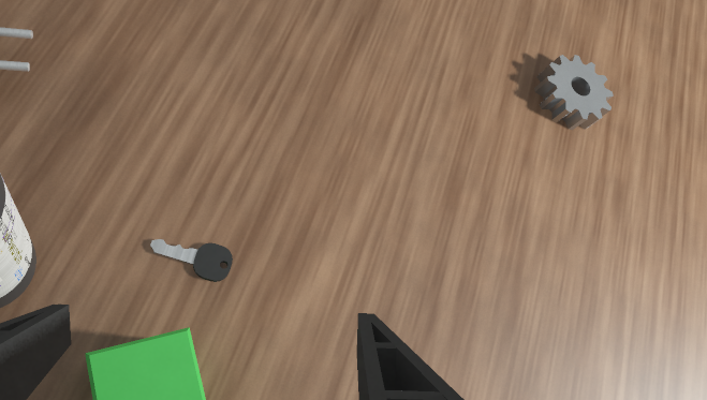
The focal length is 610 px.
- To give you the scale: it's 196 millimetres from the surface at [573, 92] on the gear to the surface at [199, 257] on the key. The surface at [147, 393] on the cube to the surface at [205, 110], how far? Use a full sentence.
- A straight line from the surface at [147, 393] on the cube to the surface at [205, 110] would be 117 millimetres long.
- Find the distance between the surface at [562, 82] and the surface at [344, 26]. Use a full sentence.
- The straight-line distance between the surface at [562, 82] and the surface at [344, 26] is 109 millimetres.
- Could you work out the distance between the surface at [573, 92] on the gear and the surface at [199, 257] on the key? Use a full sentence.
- As the crow flies, the surface at [573, 92] on the gear to the surface at [199, 257] on the key is 196 millimetres.
